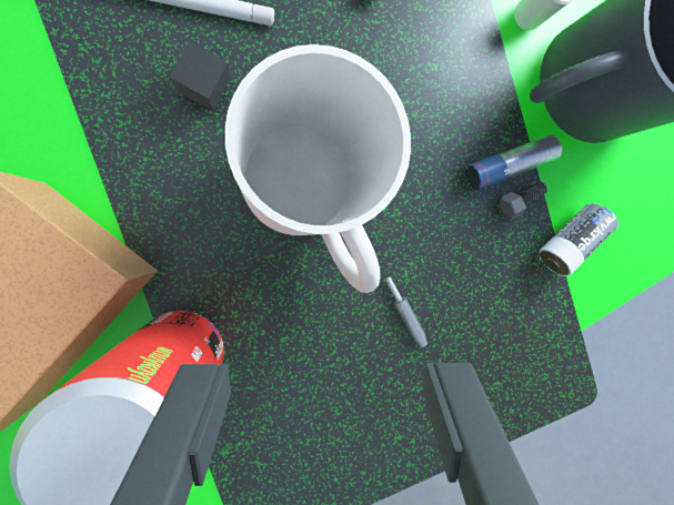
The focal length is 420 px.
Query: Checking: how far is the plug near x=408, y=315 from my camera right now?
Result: 27.9cm
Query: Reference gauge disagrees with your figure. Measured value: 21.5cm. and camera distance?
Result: 21.5cm
